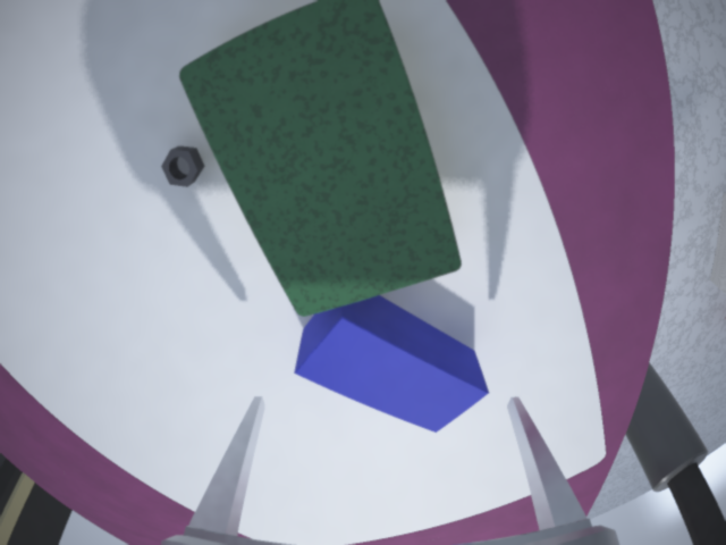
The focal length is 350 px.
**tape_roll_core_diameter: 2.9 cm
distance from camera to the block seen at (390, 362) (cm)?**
12.3 cm

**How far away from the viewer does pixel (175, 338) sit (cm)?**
15.4 cm

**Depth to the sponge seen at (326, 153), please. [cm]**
8.8 cm

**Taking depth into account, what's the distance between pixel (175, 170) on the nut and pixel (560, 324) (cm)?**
17.7 cm

